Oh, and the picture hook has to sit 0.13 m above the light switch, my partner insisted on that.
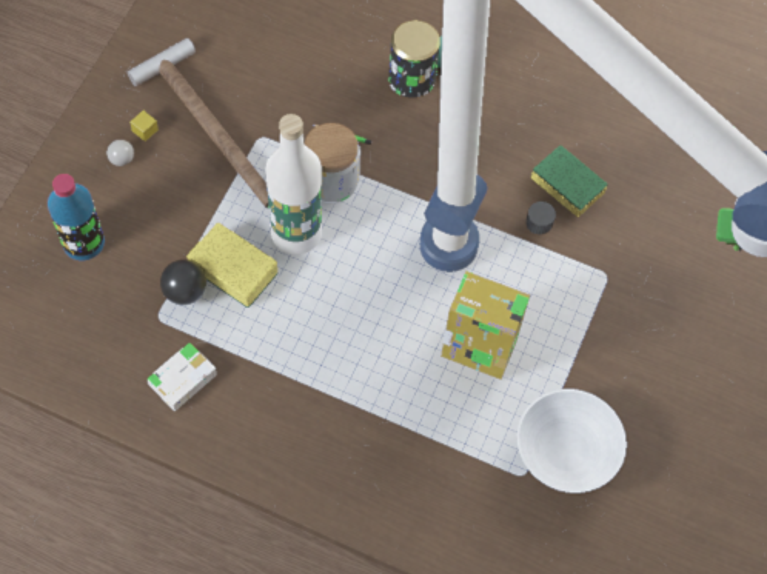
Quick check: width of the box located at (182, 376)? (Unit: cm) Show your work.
Depth ≈ 196.5 cm
Opposite edges: (160, 395), (203, 357)
Size in the image = sqrt((203 - 160)^2 + (395 - 357)^2) = 57 px
Focal length ≈ 1400 px
Actual size = depth * size in the image / focal length = 196.5 * 57 / 1400 = 8.0 cm
